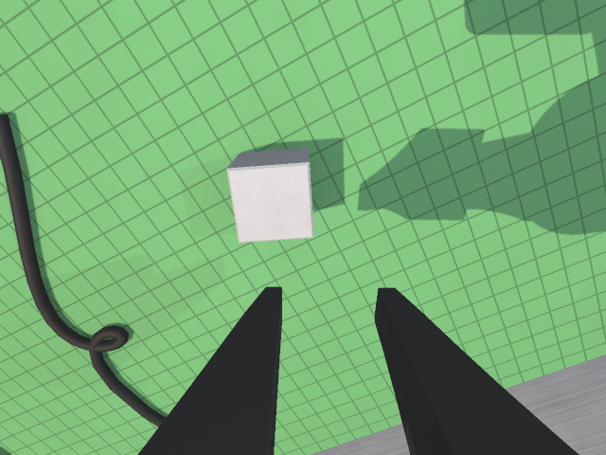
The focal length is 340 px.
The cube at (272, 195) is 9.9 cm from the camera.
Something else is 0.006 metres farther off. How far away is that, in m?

Going by the figure you gave, it's 0.105 metres.

